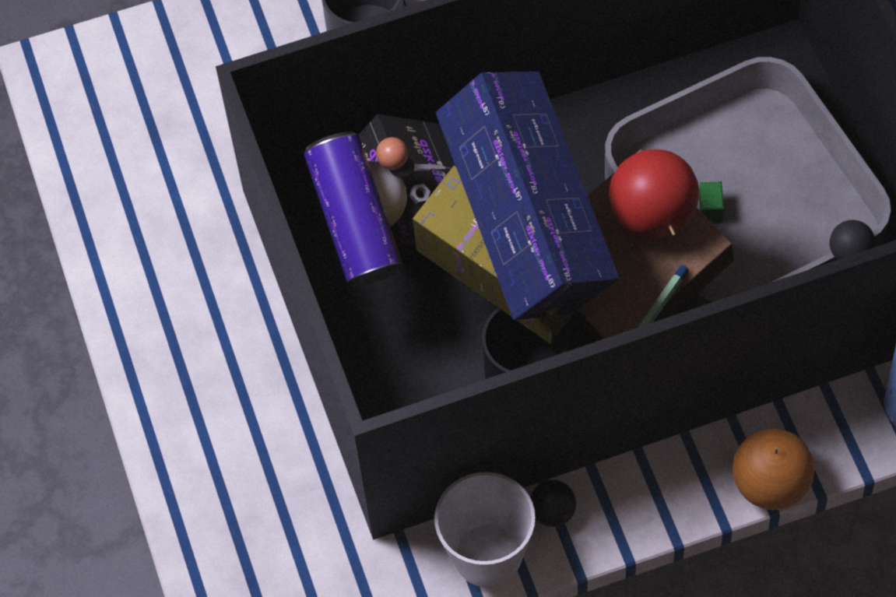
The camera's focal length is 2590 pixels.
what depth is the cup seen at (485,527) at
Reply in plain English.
Around 7.8 ft.
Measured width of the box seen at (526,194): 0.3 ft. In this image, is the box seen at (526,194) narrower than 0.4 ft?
Yes.
